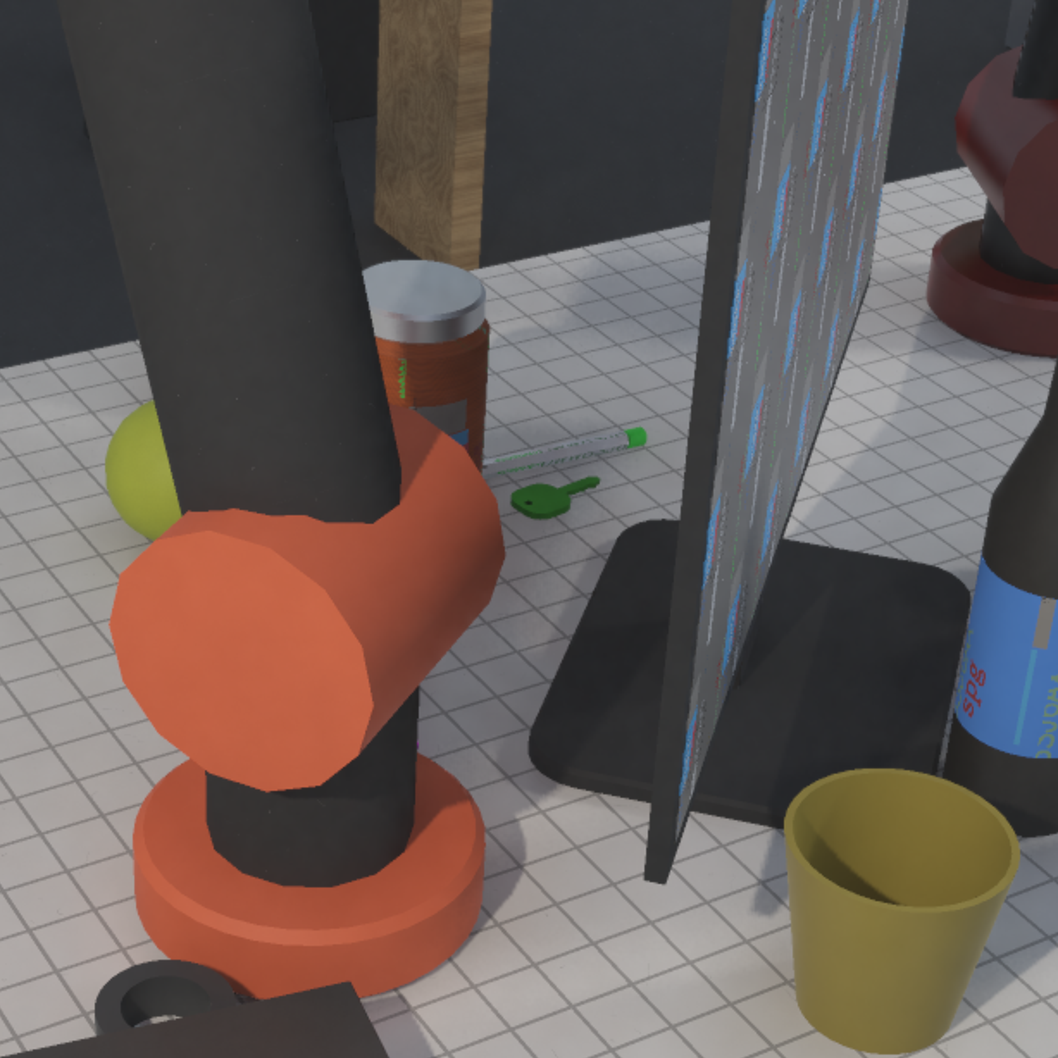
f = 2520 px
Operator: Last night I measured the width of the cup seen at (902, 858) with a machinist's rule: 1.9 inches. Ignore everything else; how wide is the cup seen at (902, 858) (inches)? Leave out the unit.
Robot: 1.9
